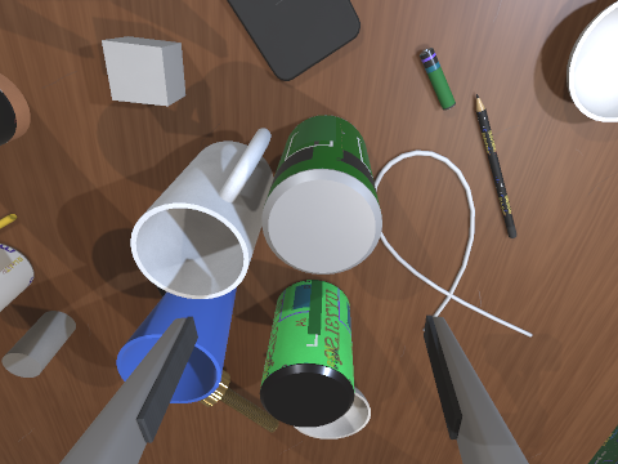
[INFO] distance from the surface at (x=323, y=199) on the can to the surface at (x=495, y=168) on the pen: 18.1 centimeters
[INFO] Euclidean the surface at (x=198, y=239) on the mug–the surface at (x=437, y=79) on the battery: 21 centimeters
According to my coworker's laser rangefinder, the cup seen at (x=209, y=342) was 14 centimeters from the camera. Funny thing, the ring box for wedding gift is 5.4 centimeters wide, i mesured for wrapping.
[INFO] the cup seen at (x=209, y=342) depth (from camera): 14 centimeters
